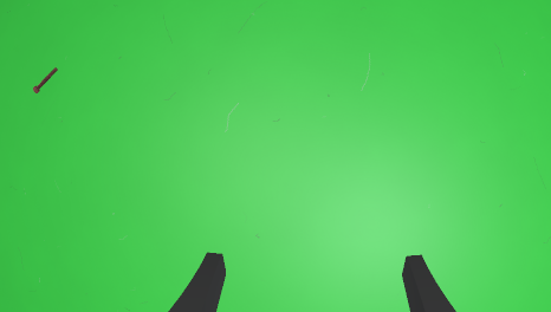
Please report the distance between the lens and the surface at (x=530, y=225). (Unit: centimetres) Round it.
Approx. 17 cm

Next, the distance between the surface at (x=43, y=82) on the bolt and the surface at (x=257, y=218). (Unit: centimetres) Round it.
Approx. 17 cm

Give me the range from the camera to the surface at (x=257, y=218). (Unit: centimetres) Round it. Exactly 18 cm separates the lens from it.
18 cm

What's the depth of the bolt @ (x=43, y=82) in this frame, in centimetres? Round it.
Approx. 20 cm

